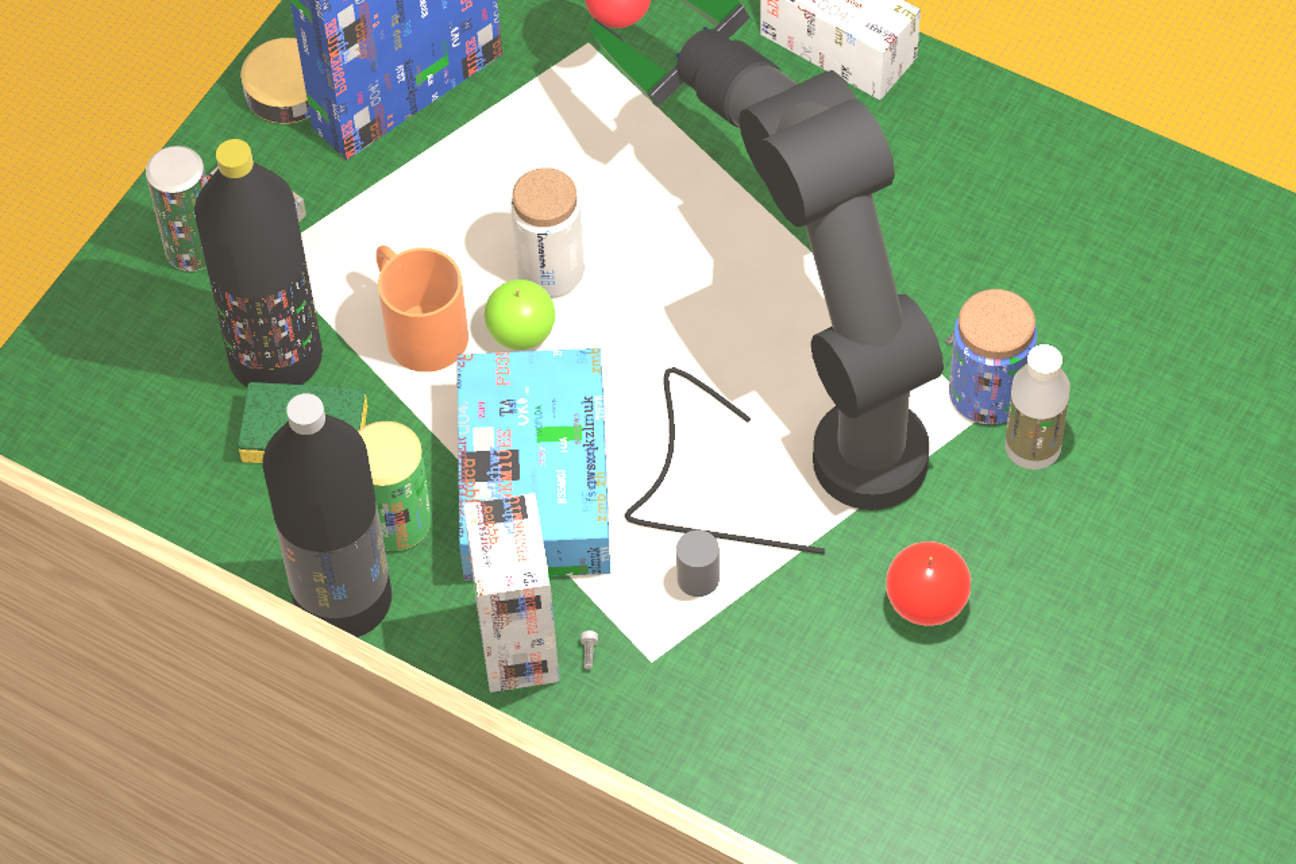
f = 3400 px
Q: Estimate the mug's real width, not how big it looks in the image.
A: roughly 0.07 m
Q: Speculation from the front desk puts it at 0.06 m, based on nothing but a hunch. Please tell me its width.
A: roughly 0.07 m
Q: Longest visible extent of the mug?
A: roughly 0.11 m
